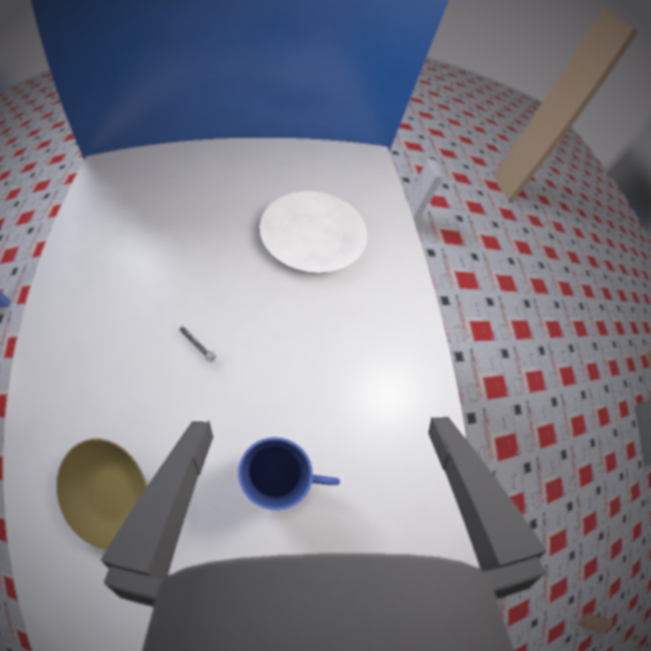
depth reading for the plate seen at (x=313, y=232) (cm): 54.8
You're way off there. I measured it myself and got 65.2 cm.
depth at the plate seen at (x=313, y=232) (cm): 65.2
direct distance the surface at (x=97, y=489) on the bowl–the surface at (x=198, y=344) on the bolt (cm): 29.9
